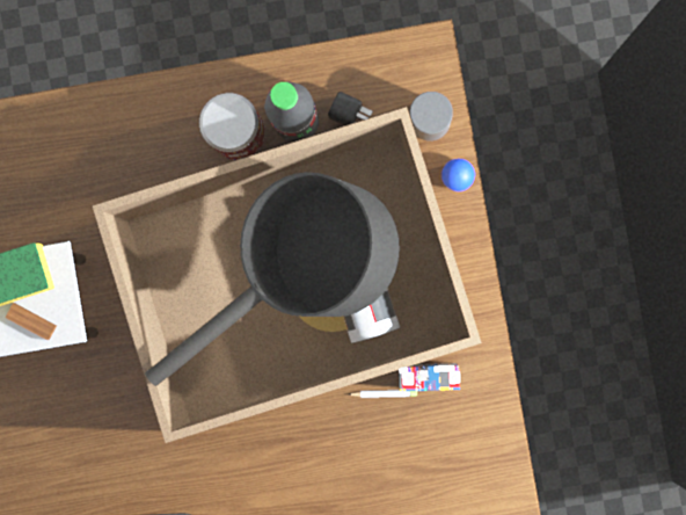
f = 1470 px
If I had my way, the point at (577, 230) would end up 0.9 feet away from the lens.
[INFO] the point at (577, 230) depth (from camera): 9.1 feet
